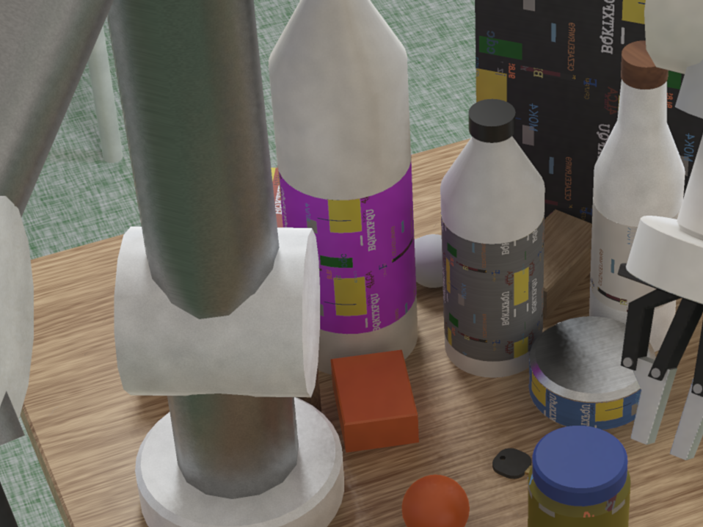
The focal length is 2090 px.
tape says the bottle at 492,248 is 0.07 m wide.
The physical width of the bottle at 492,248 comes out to 0.07 m.
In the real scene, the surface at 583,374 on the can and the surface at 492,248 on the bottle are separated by 0.11 m, point to point.
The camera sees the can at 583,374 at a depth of 1.44 m.
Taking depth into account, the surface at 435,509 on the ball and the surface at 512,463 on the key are 0.1 m apart.
